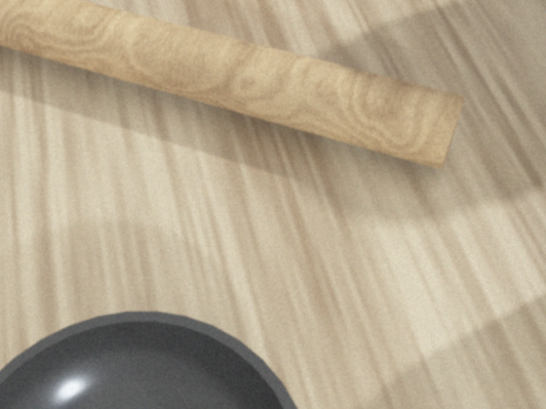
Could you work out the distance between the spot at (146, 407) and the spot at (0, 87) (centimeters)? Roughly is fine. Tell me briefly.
Approximately 14 centimeters.

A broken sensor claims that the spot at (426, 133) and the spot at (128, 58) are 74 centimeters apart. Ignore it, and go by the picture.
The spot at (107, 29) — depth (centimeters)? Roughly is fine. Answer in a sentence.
That's 24 centimeters.

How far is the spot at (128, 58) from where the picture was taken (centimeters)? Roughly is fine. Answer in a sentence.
The spot at (128, 58) sits about 24 centimeters away.

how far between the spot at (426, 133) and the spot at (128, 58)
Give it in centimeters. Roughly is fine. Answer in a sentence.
The distance is about 11 centimeters.

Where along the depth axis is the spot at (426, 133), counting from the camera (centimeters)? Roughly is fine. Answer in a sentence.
It's about 21 centimeters away.

